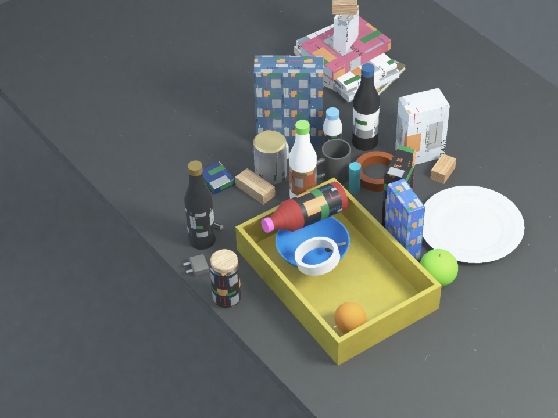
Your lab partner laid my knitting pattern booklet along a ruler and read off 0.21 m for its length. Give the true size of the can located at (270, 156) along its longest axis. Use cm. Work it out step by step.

Distance: about 292.5 cm
Endpoints: (269, 130), (270, 183)
Apparent size = sqrt((270 - 269)^2 + (183 - 130)^2) = 53 px
Focal length: about 1290 px
Physical size = distance * apparent size / focal length = 292.5 * 53 / 1290 = 12.0 cm
